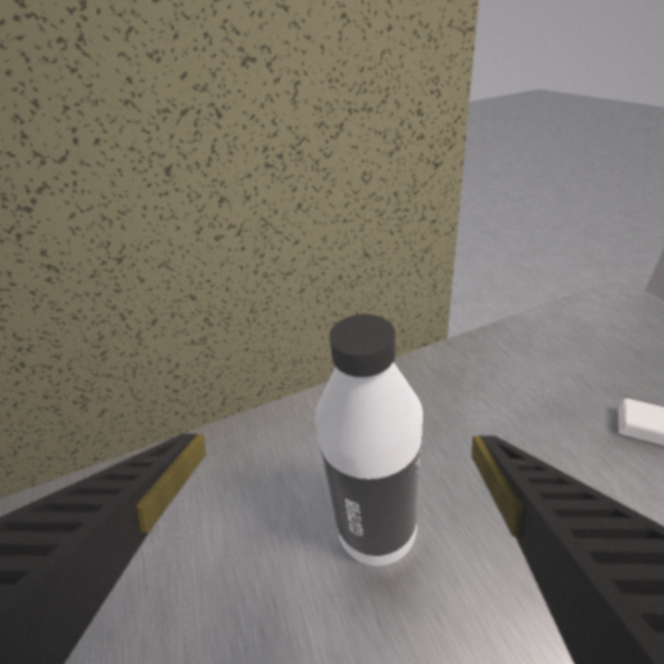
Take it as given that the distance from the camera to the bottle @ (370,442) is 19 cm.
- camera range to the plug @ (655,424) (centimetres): 31
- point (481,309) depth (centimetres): 161
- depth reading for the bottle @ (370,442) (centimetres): 19
